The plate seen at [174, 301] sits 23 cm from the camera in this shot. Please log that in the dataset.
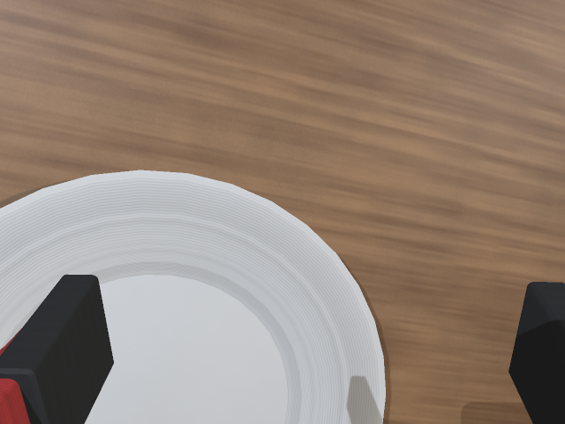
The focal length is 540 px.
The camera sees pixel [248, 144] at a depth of 23 cm.
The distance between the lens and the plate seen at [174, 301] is 23 cm.
